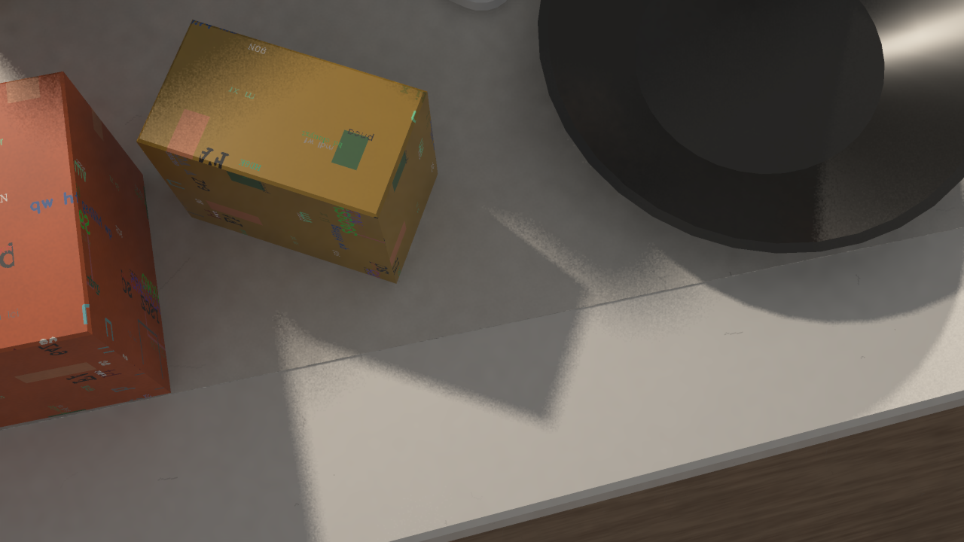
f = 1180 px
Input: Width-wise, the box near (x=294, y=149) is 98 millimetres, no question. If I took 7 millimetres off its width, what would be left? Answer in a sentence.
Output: That comes to 91 millimetres.
